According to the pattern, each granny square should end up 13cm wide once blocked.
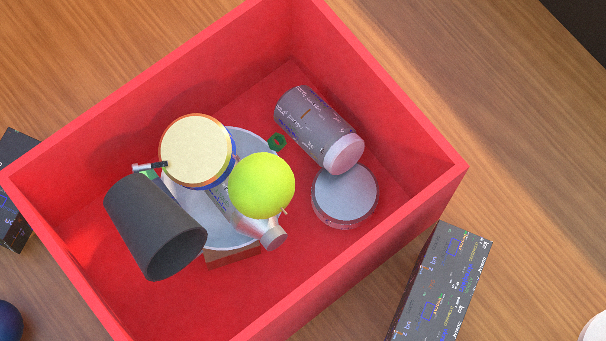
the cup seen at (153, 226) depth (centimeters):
102
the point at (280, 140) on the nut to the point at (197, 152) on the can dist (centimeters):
12
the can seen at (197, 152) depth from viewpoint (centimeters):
110
